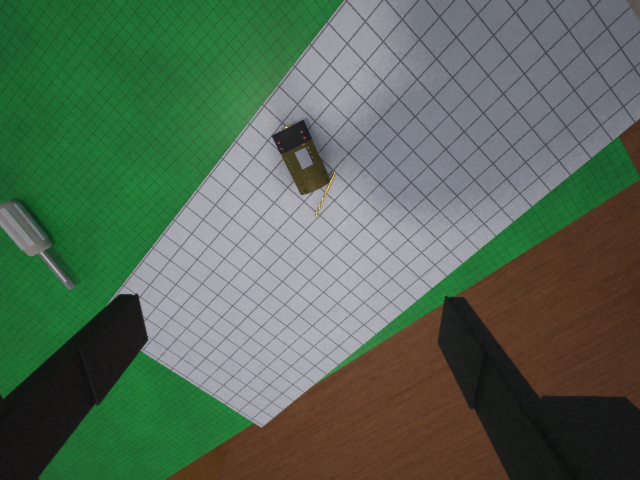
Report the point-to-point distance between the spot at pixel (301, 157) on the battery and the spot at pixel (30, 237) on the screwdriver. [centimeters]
30.2 centimeters.
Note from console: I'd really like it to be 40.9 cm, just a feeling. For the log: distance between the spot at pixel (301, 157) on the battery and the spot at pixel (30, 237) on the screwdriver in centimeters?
30.2 centimeters.
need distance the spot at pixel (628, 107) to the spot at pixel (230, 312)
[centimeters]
45.6 centimeters.
